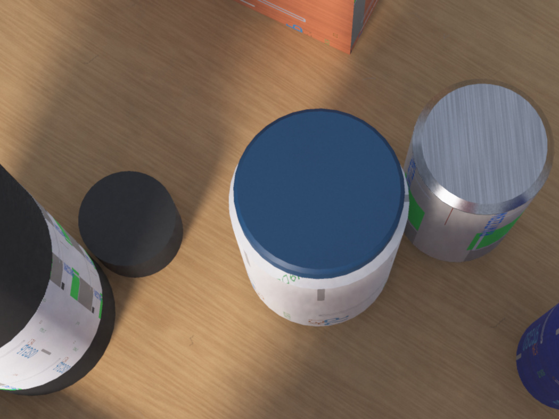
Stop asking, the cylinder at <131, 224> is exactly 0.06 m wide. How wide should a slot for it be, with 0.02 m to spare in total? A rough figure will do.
0.08 m
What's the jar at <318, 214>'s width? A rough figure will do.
0.08 m
